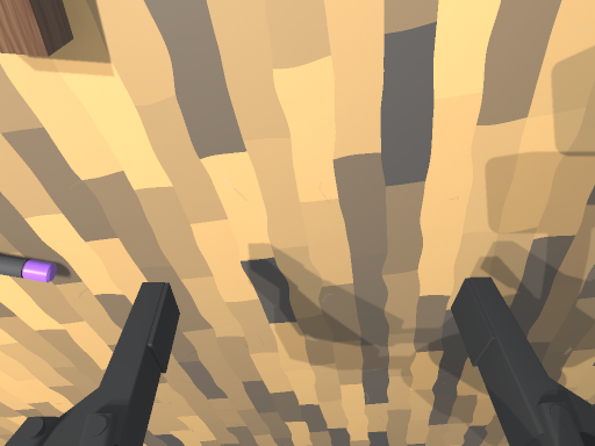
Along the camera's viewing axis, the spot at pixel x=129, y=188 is 157 mm out.
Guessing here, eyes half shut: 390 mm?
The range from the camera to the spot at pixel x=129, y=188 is 157 mm.
